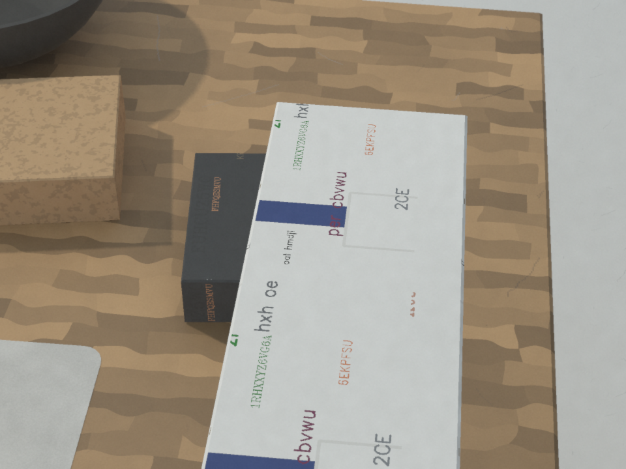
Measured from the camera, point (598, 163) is 75 inches away.
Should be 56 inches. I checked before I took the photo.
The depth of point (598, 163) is 56 inches.
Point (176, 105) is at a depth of 20 inches.
